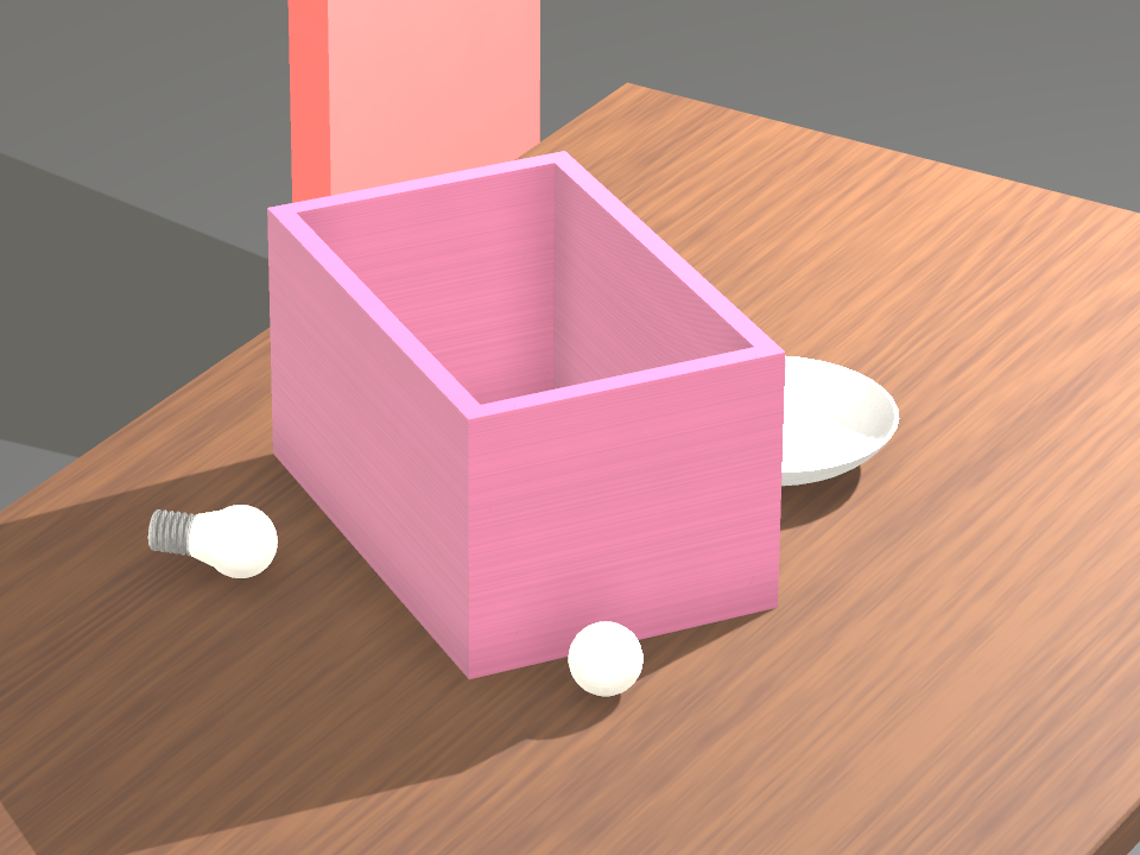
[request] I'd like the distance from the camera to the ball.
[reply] 2.84 m
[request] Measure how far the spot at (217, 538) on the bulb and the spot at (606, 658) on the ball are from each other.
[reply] 0.27 m
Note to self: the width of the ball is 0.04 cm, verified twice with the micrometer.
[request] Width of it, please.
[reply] About 0.04 m, going by the photo. Is 0.04 cm a typo?
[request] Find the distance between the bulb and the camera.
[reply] 2.96 m
